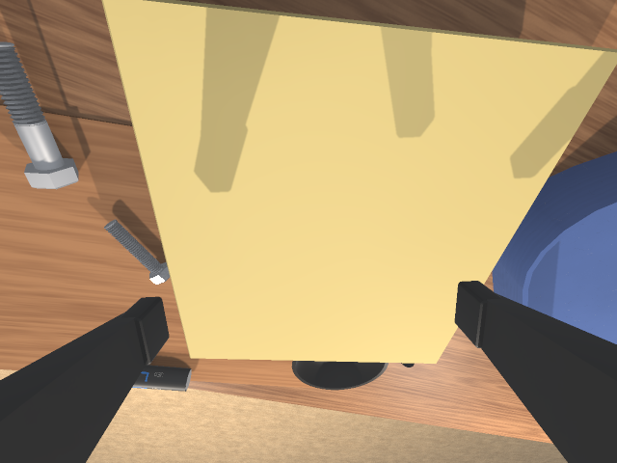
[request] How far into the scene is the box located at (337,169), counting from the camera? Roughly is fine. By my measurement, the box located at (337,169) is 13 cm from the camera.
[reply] 13 cm
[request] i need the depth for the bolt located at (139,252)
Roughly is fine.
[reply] ~22 cm
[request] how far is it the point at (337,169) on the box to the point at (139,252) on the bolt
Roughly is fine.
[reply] ~17 cm
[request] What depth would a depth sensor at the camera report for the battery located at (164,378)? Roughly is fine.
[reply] ~30 cm
